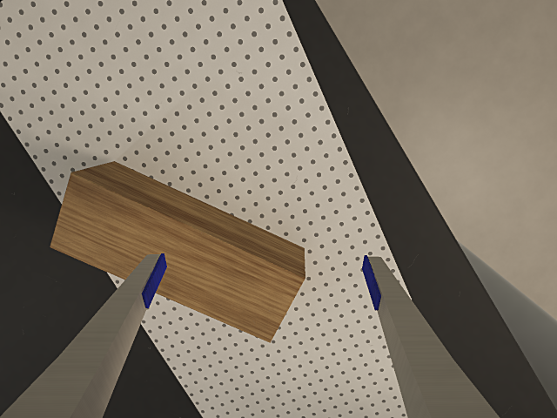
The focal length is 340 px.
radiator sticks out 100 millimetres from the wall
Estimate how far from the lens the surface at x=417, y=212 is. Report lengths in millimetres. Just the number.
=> 267
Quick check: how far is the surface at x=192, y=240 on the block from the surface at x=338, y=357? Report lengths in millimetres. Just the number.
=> 180
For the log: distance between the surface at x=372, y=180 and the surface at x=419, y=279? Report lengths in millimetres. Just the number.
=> 95
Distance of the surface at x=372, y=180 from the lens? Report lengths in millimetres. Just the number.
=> 263
